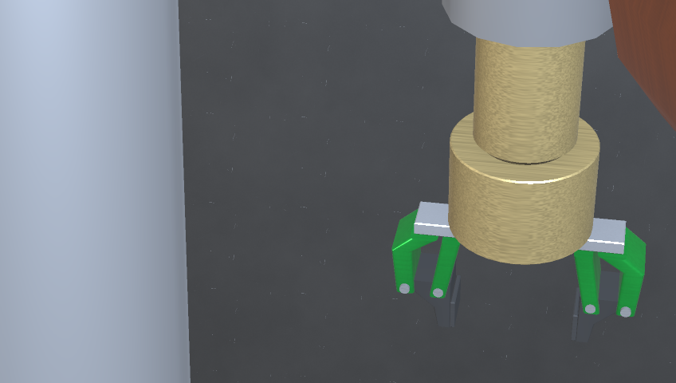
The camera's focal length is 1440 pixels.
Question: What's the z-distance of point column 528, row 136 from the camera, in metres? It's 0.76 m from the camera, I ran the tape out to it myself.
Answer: 0.76 m

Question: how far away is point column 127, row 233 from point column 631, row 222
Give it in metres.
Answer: about 0.85 m

